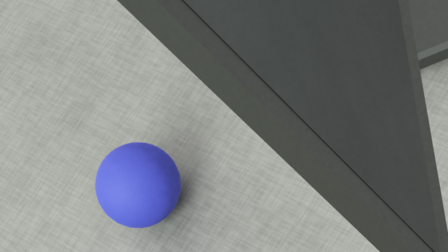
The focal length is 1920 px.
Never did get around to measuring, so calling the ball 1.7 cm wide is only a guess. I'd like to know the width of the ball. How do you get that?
Distance ≈ 81.9 cm
Edge pixels: (95, 185), (180, 185)
Size in pixels = 180 - 95 = 85 px
True size = distance × size in pixels / focal length = 81.9 × 85 / 1920 = 3.6 cm
